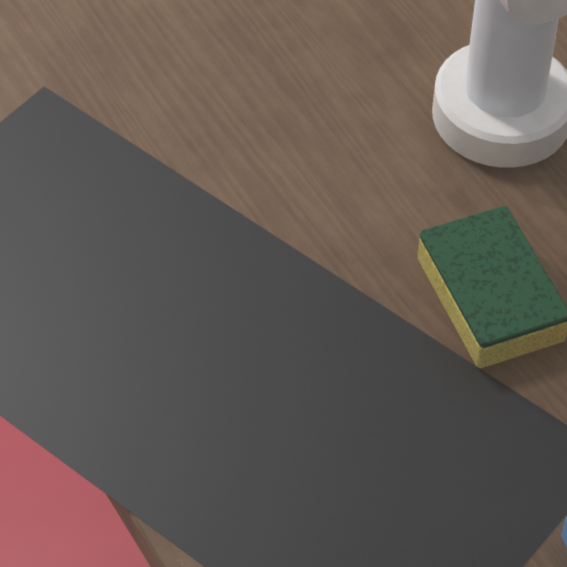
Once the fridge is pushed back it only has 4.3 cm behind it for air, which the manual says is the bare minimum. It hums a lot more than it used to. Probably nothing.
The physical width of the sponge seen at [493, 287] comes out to 7 cm.
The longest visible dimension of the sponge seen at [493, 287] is 11 cm.
